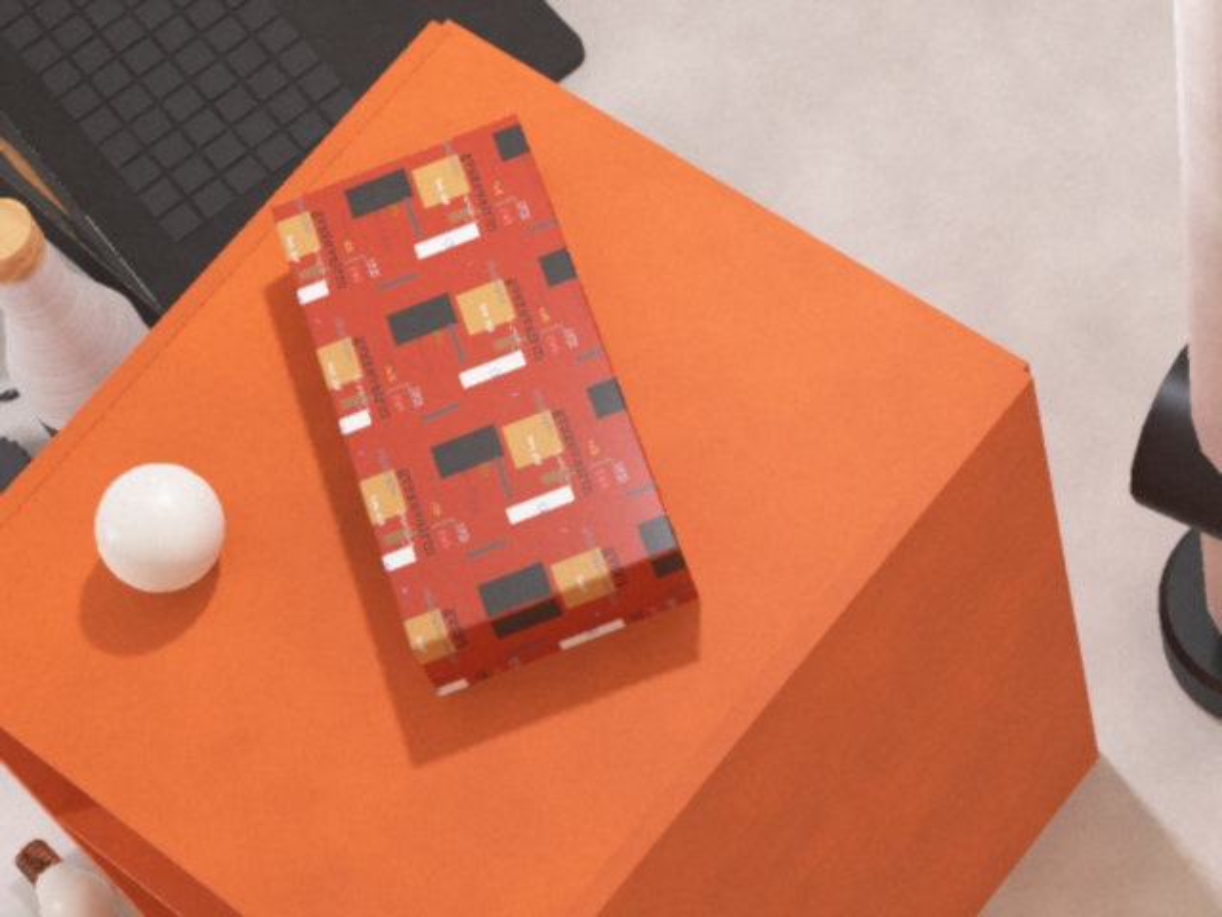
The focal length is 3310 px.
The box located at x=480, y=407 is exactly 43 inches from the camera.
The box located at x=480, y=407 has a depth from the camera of 43 inches.
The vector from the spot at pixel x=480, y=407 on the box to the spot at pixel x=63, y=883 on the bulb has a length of 16.7 inches.
